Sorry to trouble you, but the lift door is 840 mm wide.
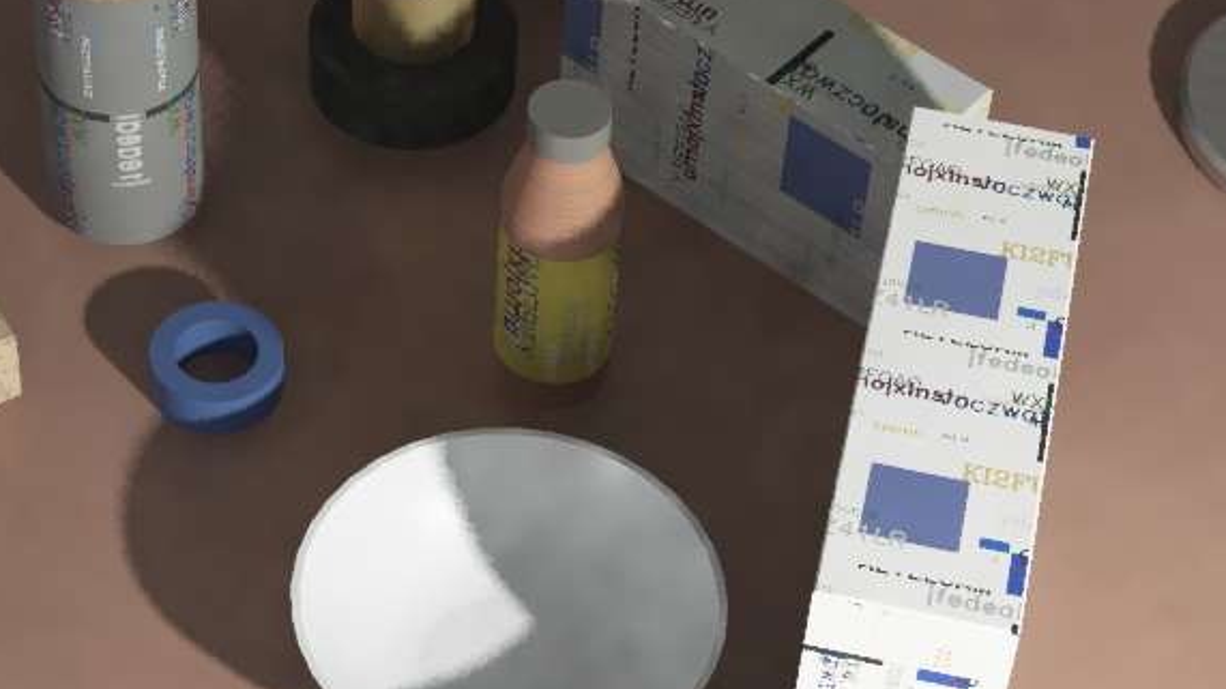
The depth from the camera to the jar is 1237 mm.
